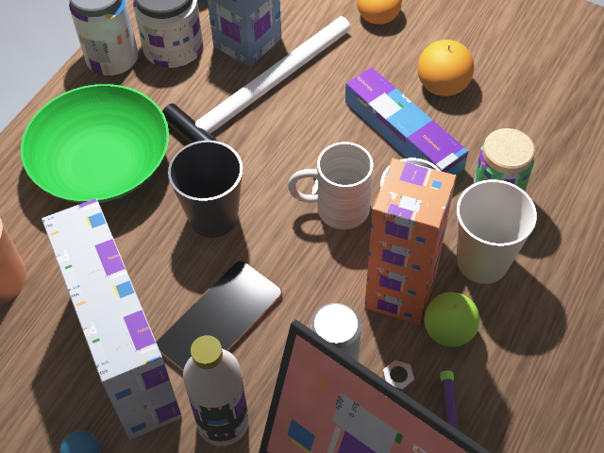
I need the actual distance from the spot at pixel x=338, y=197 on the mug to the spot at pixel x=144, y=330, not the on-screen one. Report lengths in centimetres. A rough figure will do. ~31 centimeters.
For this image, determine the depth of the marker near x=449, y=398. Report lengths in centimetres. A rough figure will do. ~107 centimeters.
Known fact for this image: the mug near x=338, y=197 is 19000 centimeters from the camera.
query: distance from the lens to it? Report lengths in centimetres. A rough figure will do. About 116 centimeters, going by the photo. Is 19000 centimeters a typo?
